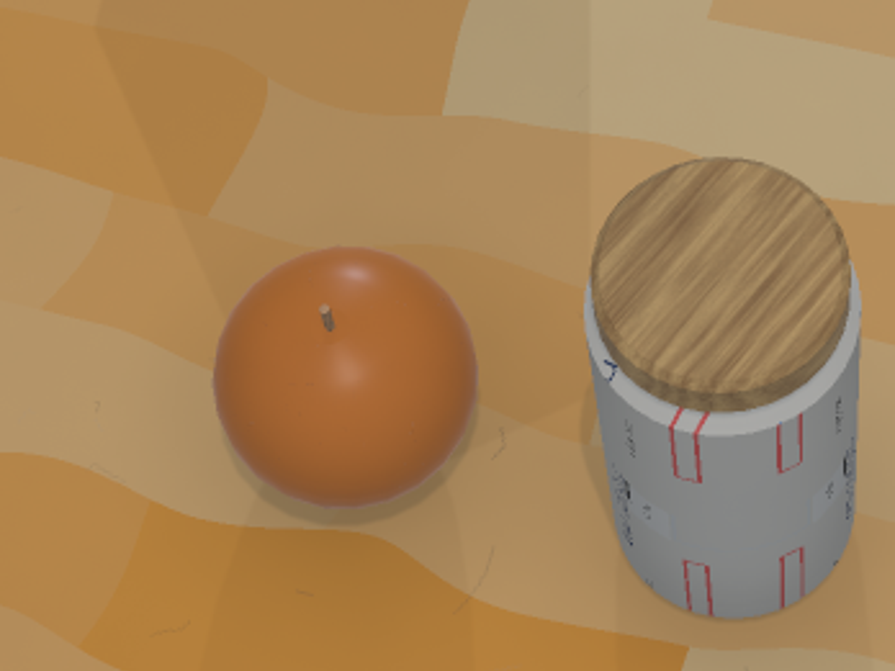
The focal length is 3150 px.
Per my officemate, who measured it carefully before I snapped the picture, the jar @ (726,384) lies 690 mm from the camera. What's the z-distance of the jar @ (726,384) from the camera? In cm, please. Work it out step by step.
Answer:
Distance ≈ 69.0 cm (as stated)
So the depth is 69.0 cm.
